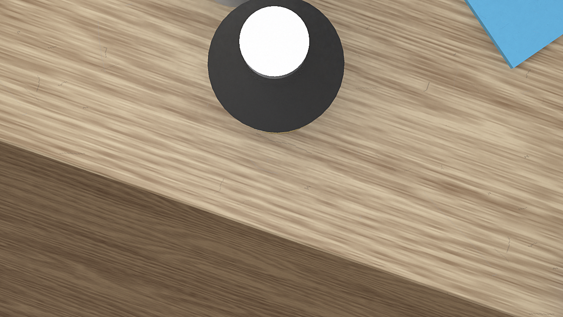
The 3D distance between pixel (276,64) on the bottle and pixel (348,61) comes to 31 cm.
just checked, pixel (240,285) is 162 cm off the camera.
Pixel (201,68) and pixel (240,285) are 97 cm apart.
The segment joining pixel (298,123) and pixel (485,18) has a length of 25 cm.
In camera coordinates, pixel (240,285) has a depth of 162 cm.
